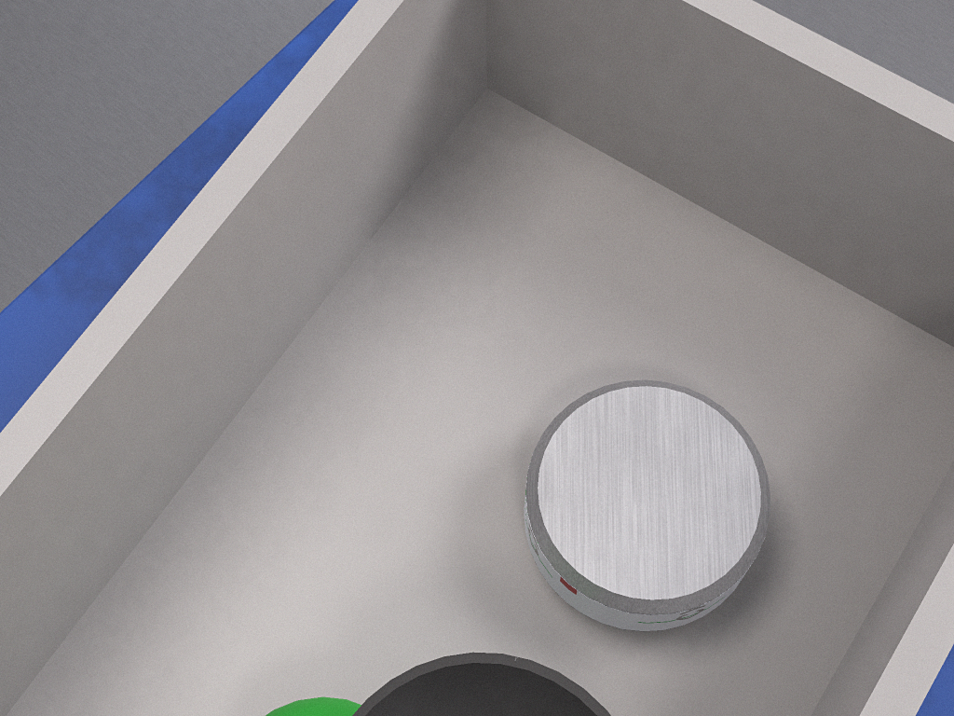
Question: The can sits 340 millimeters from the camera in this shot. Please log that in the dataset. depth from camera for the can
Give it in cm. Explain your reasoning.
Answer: Distance from the camera = 34.0 cm (given)
So the depth is 34.0 cm.
